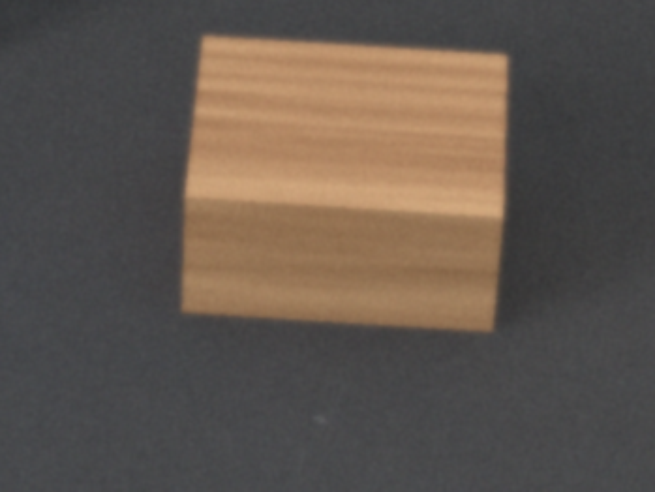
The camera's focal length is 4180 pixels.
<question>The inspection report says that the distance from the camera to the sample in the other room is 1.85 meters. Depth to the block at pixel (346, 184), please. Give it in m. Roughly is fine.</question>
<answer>about 0.46 meters</answer>
